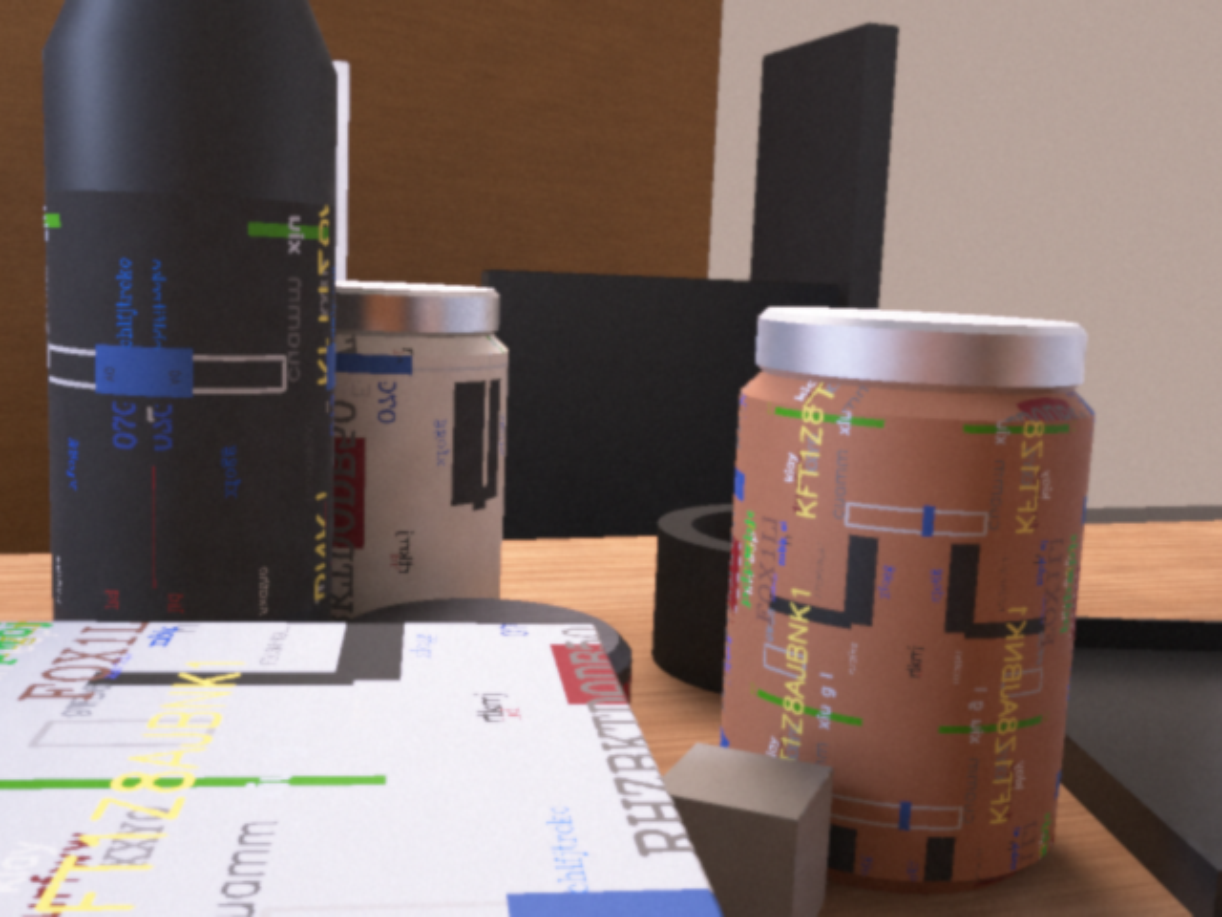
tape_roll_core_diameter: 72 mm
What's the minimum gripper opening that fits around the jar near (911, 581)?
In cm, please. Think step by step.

Distance from the camera: about 30.5 cm
Edge pixels: (730, 592), (1075, 612)
Size in the image = sqrt((1075 - 730)^2 + (612 - 592)^2) = 346 px
Focal length: about 1320 px
Actual size = distance from the camera * size in the image / focal length = 30.5 * 346 / 1320 = 8.0 cm
